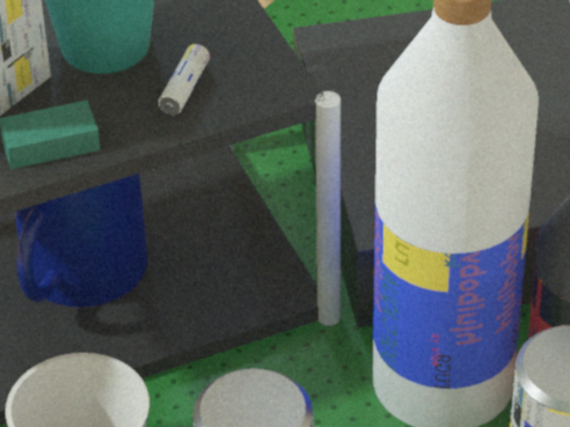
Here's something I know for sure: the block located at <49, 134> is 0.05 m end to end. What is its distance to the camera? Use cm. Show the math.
Physical span = 5.0 cm (your figure)
Edges: (4, 144), (95, 124)
Span in pixels = sqrt((95 - 4)**2 + (144 - 124)**2) = 93 px
Focal length ~ 2130 px
Depth = focal length * physical span / span in pixels = 2130 * 5.0 / 93 = 114.5 cm
